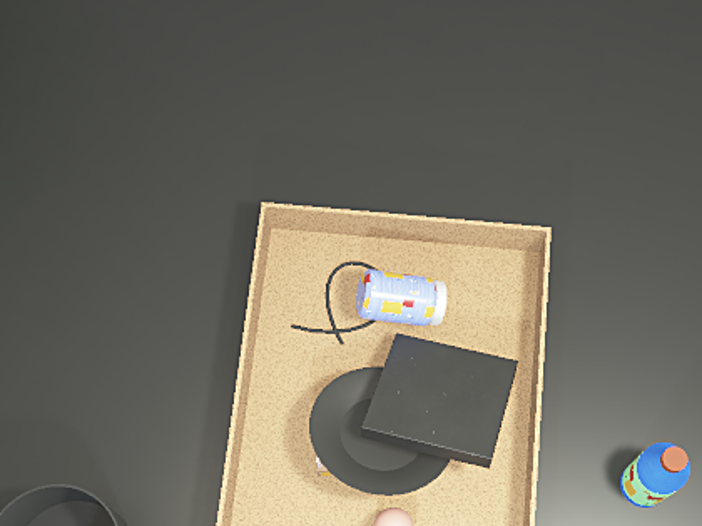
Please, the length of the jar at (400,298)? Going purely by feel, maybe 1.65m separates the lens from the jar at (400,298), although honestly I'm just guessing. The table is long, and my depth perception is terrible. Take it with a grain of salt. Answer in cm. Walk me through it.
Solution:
Distance from the camera ≈ 144.0 cm
Edge pixels: (356, 292), (446, 304)
Apparent span = √((446 − 356)² + (304 − 292)²) = 91 px
Focal length ≈ 1070 px
Real span = distance from the camera × apparent span / focal length = 144.0 × 91 / 1070 = 12.2 cm
